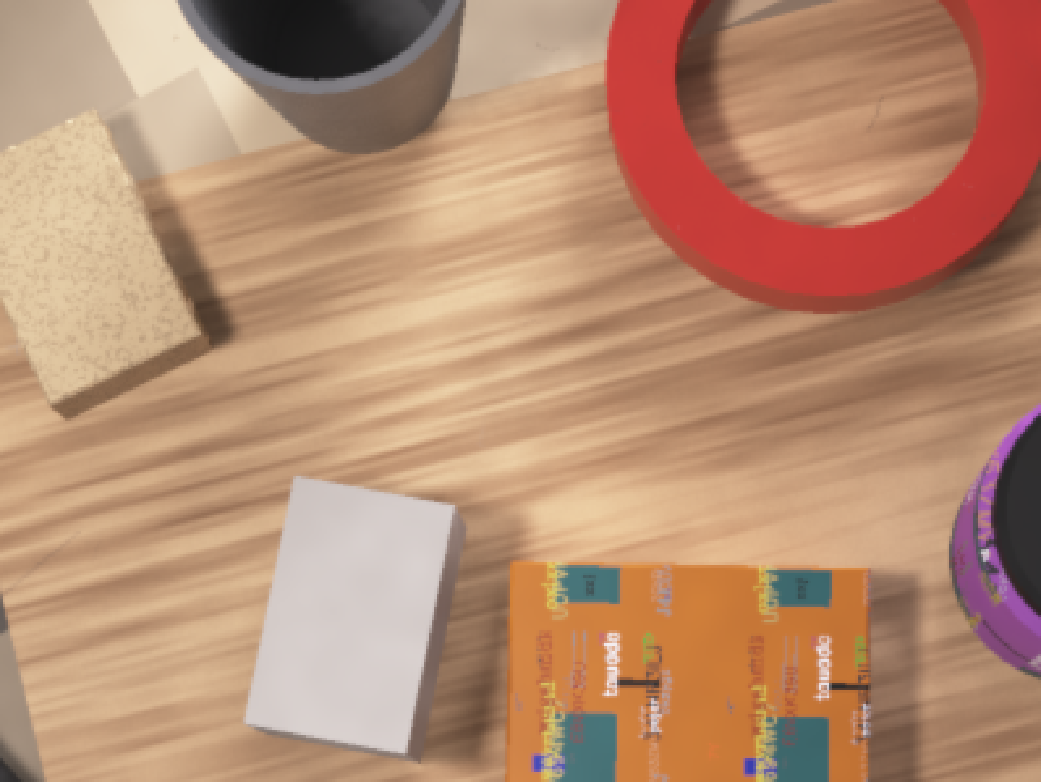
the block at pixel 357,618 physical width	1.6 inches
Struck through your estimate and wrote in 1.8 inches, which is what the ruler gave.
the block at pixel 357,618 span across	1.8 inches
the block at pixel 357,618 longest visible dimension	2.6 inches
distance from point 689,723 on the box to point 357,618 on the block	3.7 inches
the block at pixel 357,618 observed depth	34.2 inches
